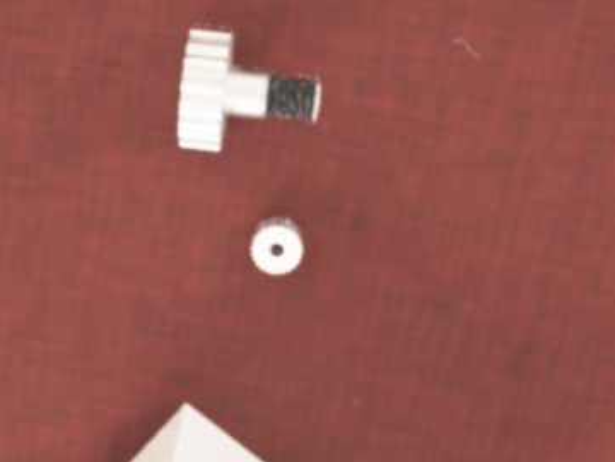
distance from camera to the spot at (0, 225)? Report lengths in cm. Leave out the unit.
39.1
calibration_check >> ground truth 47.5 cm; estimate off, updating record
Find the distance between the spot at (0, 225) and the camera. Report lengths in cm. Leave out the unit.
47.5
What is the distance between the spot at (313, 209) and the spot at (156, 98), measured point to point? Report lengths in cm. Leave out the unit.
9.9
